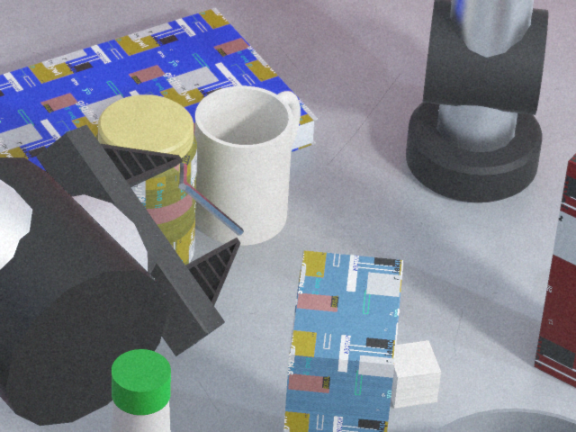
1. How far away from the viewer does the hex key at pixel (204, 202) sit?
roughly 1.53 m
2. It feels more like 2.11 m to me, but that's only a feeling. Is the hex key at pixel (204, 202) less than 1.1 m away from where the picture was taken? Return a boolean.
false
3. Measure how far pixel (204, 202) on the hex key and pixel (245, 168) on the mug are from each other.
roughly 0.12 m
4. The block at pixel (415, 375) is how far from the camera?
roughly 1.56 m
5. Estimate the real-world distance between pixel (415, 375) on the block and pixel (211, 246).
roughly 0.21 m
